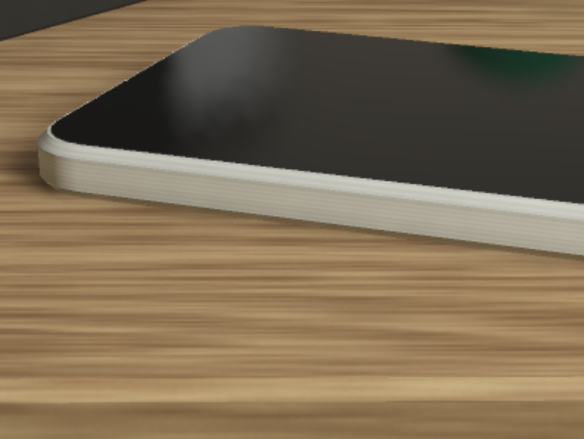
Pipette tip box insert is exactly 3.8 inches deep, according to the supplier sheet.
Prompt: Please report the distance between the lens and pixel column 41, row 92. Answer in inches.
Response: 11.9 inches

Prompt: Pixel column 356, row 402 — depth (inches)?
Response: 7.6 inches

